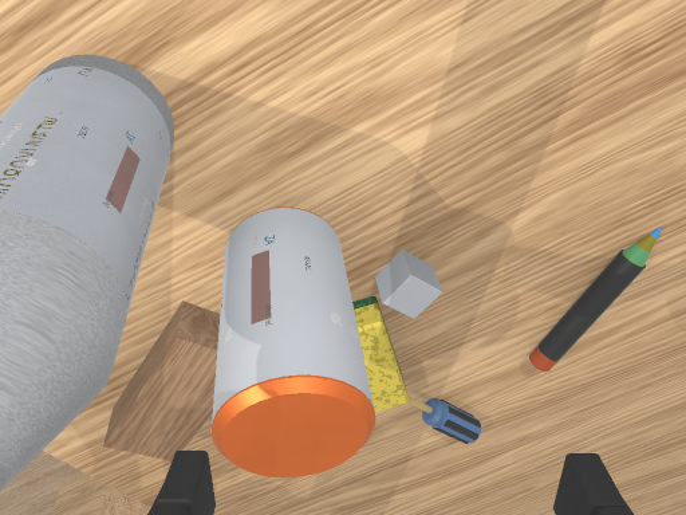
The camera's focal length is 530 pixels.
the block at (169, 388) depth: 32 cm.
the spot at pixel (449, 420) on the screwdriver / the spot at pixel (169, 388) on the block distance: 20.7 cm.
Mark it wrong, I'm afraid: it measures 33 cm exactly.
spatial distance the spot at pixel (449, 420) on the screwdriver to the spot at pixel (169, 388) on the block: 33 cm.
